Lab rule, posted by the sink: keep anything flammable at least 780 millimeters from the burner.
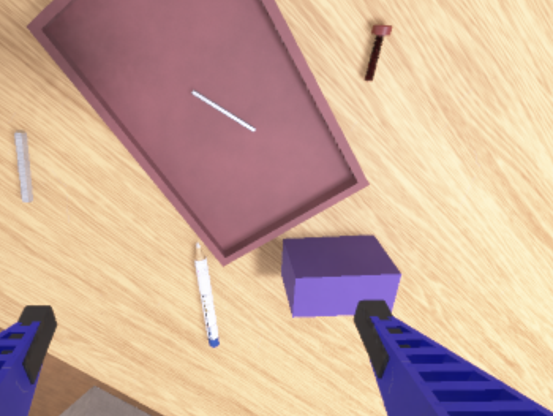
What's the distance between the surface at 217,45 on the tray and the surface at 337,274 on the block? The vector from the surface at 217,45 on the tray to the surface at 337,274 on the block has a length of 173 millimeters.
